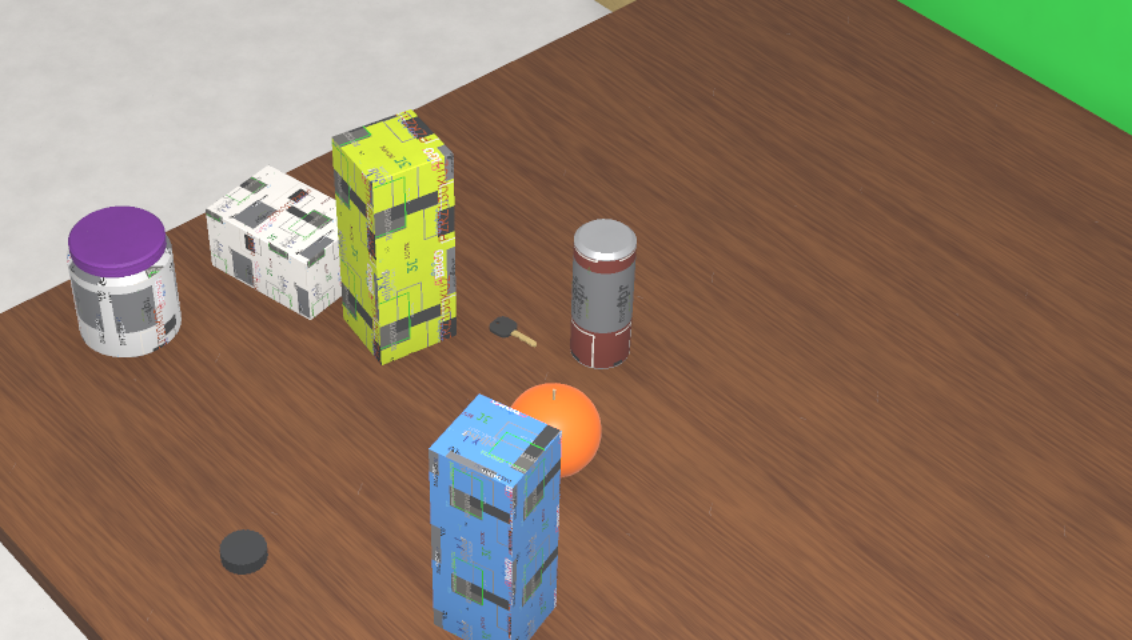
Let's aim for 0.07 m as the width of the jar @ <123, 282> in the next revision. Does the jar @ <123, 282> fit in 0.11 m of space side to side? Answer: Yes.
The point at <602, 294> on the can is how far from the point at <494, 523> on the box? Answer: 0.33 m.
